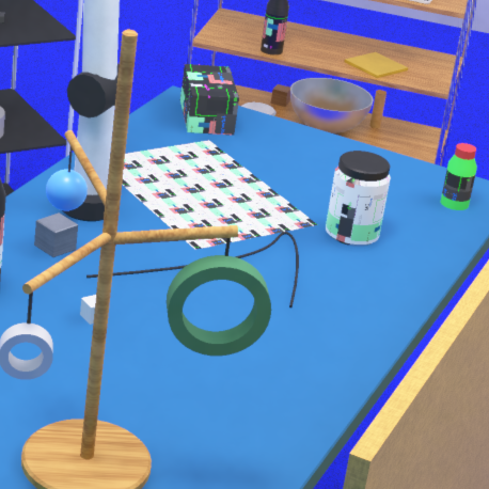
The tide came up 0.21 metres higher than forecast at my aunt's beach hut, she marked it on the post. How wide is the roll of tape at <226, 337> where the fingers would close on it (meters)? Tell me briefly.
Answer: 0.1 metres wide.
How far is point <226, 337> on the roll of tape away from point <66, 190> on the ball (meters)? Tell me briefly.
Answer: 0.22 metres or so.
